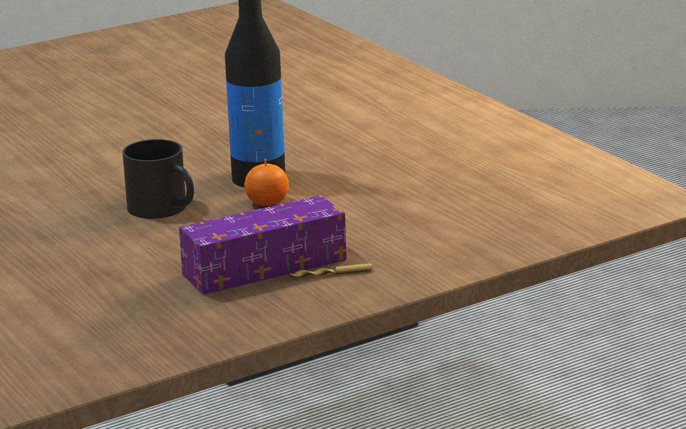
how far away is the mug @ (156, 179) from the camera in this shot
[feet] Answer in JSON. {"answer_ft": 7.8}
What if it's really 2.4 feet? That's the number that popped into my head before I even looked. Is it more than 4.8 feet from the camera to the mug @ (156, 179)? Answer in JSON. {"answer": true}
